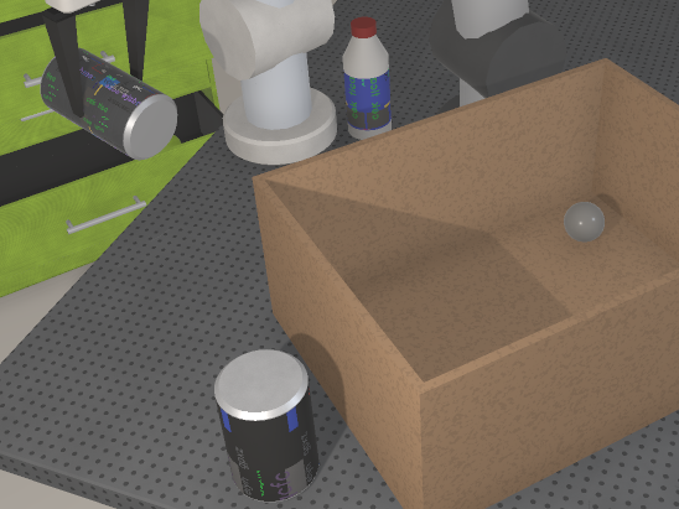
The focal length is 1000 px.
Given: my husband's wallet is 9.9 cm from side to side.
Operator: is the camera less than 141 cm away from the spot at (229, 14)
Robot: yep
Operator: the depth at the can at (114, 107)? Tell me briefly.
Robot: Estimated at 90 cm.
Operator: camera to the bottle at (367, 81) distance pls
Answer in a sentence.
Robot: Its depth is about 118.2 cm.
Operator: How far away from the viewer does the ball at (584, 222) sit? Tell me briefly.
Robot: 102.7 cm or so.
